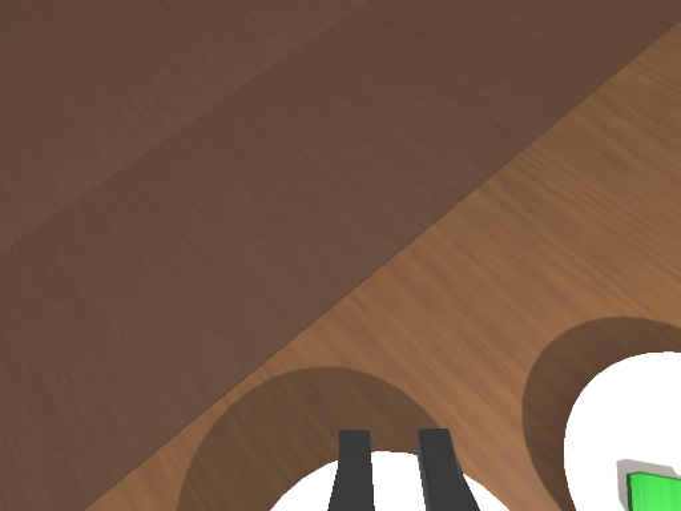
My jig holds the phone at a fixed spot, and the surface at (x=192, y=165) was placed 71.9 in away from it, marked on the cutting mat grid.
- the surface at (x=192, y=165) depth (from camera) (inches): 71.9
